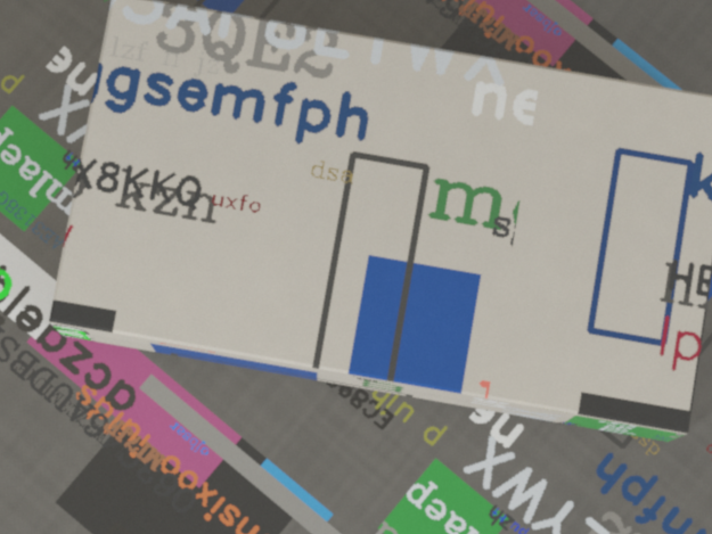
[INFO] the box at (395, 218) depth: 62.1 centimeters
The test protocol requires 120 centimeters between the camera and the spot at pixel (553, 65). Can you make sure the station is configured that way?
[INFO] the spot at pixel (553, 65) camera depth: 66.6 centimeters
